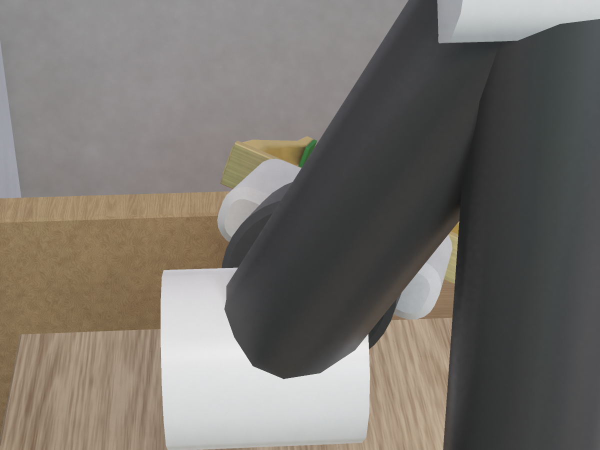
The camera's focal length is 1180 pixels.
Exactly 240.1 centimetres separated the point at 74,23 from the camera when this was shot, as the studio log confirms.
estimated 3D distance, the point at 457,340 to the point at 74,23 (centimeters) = 220
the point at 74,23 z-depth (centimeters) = 240.1
